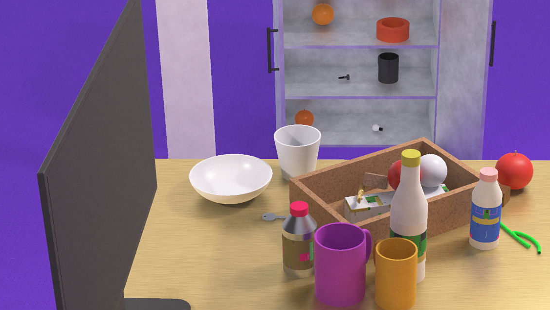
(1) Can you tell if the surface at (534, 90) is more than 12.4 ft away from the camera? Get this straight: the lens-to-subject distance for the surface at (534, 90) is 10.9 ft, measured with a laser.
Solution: no
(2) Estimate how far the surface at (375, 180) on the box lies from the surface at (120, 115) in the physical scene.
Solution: 1.5 ft
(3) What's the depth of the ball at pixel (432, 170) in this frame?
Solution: The depth is 5.1 ft.
